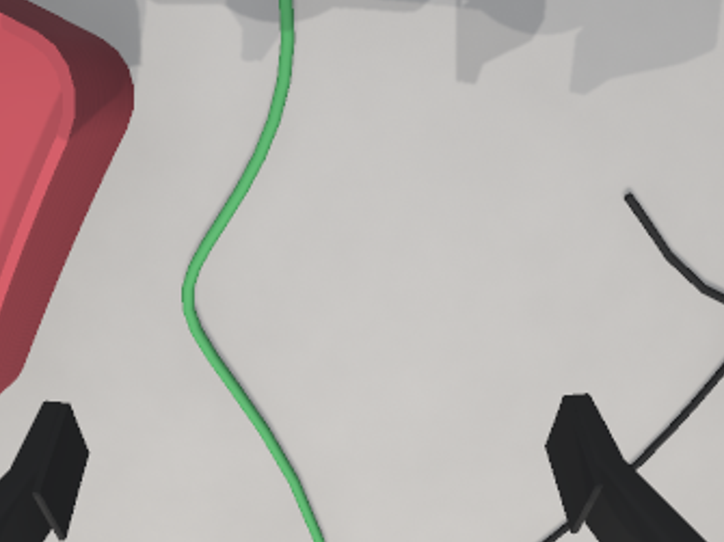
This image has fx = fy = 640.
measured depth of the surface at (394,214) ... 23.2 centimeters
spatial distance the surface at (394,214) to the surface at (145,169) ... 9.4 centimeters
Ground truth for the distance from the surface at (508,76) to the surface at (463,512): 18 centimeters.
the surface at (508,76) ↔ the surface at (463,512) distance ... 18 centimeters
